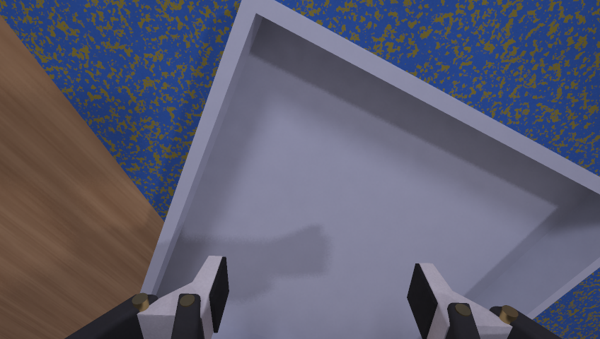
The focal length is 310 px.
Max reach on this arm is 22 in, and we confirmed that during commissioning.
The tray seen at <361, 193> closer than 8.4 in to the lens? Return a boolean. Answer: True
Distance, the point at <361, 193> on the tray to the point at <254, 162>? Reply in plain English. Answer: Estimated: 2.5 in.
